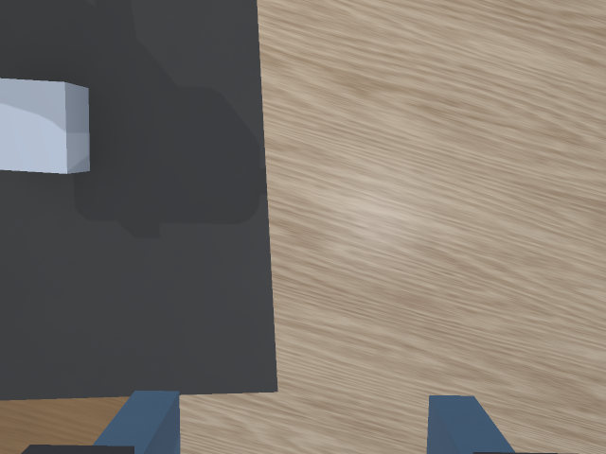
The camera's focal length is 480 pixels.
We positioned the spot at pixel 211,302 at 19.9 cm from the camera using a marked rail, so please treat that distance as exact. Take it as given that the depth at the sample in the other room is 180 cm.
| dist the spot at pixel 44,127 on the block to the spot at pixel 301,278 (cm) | 57.6 |
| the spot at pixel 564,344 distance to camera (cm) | 74 |
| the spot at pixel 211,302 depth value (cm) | 19.9 |
